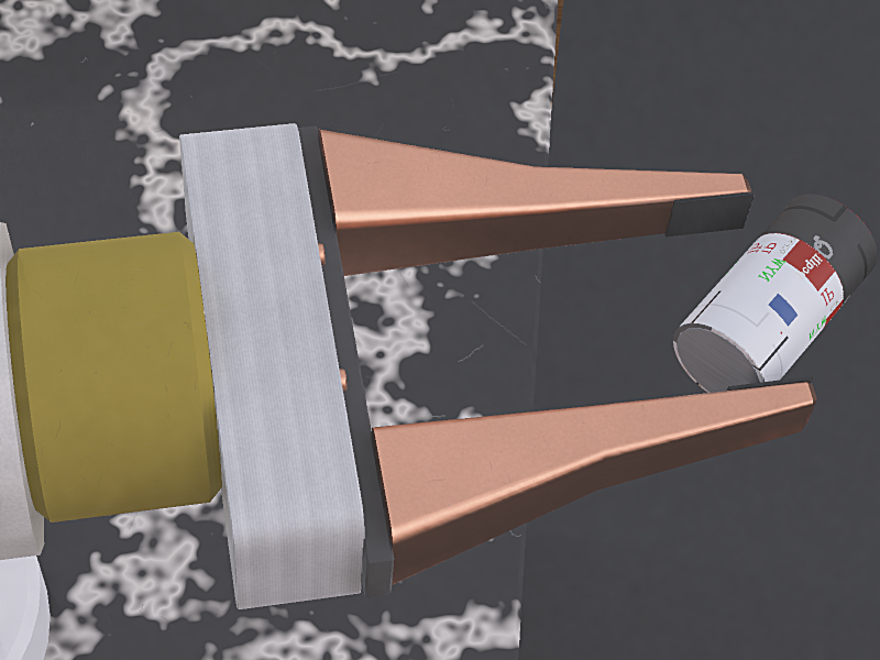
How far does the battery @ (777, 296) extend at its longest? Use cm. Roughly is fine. 6
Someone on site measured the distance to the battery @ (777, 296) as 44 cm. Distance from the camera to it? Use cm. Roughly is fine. 44
